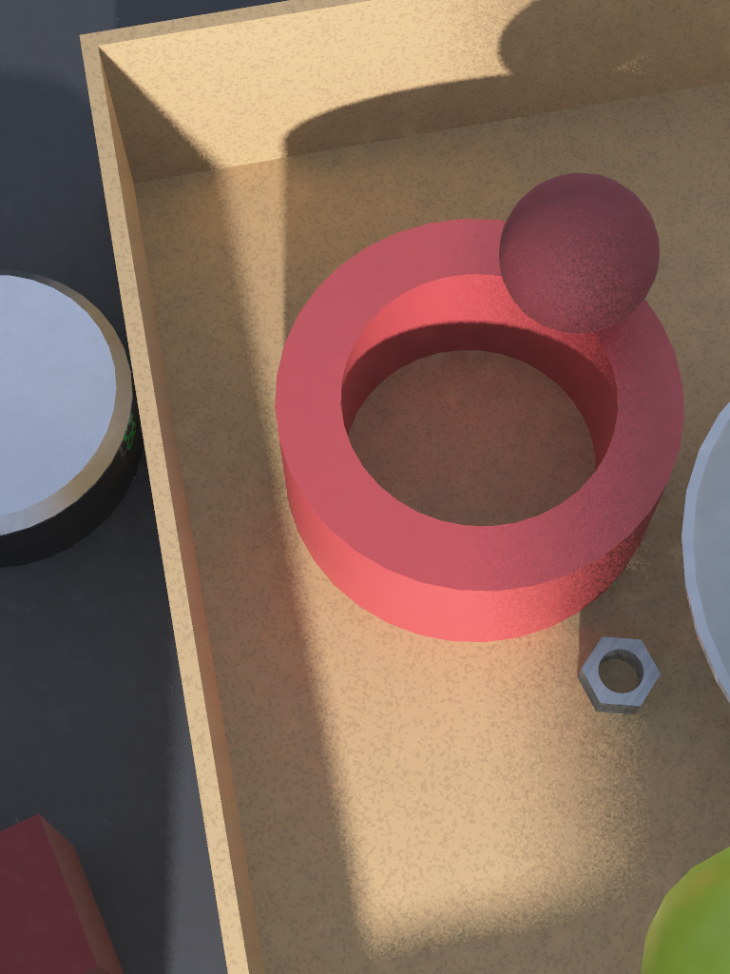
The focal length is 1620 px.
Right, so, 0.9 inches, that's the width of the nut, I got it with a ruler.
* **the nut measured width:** 0.9 inches
